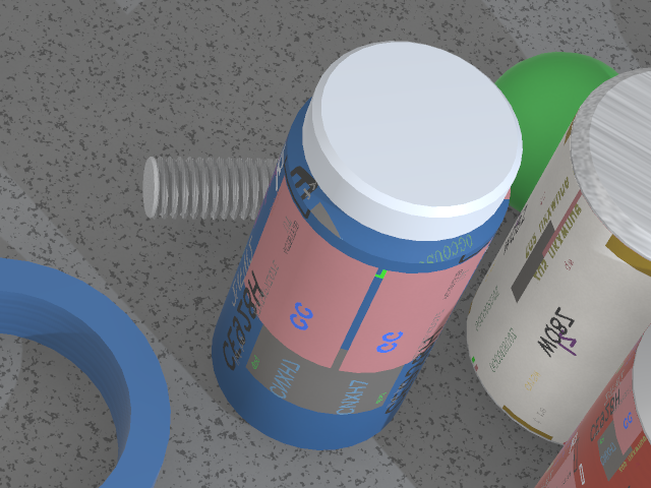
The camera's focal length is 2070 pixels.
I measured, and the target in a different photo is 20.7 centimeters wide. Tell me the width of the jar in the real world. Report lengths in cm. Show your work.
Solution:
Distance: about 57.5 cm
Endpoints: (264, 197), (461, 295)
Size in the image = sqrt((461 - 264)^2 + (295 - 197)^2) = 220 px
True size = distance * size in the image / focal length = 57.5 * 220 / 2070 = 6.1 cm
